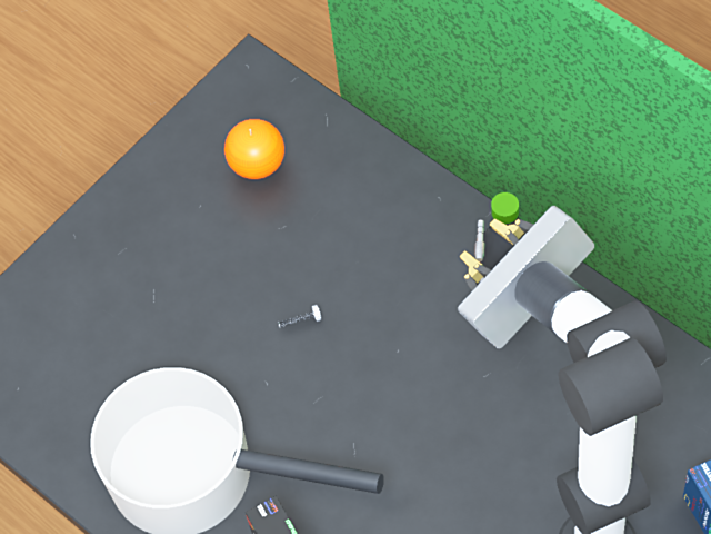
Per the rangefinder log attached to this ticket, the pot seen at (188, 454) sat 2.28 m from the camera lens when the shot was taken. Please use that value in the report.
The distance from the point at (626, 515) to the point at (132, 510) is 0.55 m.
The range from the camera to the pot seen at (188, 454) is 2.28 m.
